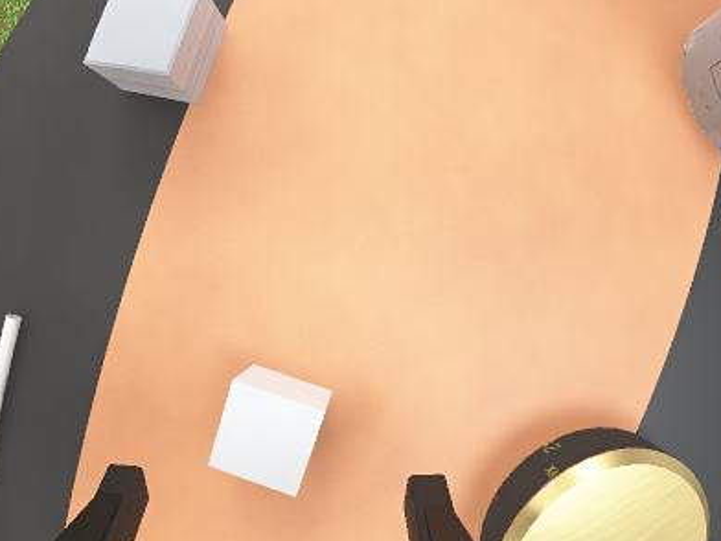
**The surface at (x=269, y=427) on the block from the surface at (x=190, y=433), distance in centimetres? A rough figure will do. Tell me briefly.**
Roughly 5 cm in a straight line.

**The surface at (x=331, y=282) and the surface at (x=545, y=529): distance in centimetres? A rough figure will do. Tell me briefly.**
Roughly 11 cm.

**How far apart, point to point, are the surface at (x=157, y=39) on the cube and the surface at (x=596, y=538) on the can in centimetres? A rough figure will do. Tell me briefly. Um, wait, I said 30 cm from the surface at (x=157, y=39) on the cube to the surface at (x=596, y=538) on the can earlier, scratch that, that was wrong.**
It comes to 21 cm.

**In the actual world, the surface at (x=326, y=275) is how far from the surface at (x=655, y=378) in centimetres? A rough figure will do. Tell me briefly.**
13 cm or so.

